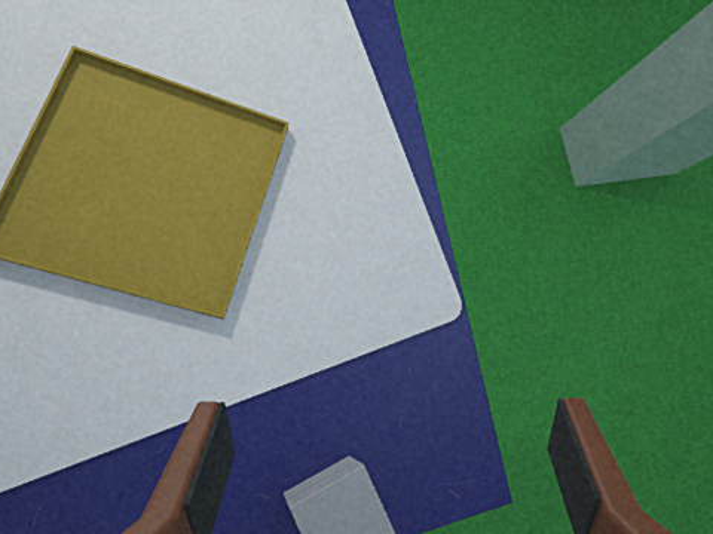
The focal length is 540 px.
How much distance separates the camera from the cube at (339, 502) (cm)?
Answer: 36.7 centimetres.
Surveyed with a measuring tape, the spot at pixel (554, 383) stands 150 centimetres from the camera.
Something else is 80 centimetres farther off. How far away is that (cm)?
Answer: 230 centimetres.
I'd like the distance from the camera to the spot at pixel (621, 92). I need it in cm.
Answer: 140.8 centimetres.
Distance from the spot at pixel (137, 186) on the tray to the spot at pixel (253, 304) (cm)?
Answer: 13 centimetres.
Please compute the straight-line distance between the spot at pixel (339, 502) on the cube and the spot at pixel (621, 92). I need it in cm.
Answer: 141.9 centimetres.
